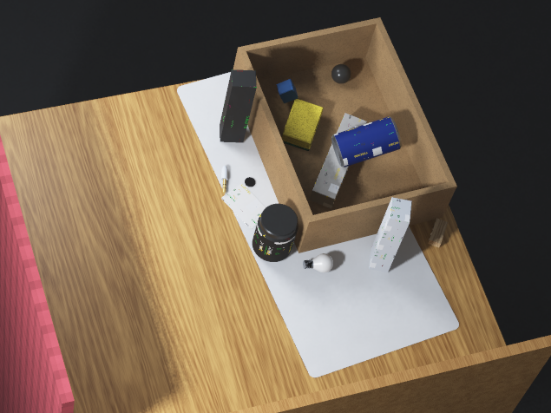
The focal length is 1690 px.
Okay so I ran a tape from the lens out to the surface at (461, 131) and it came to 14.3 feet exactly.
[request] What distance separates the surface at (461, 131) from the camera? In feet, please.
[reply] 14.3
